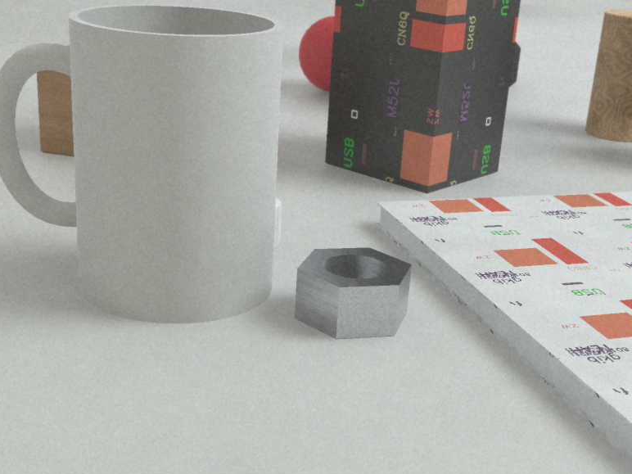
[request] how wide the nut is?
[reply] The nut: about 4.1 cm.
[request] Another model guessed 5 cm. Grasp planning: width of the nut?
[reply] I'd say 4.1 cm.
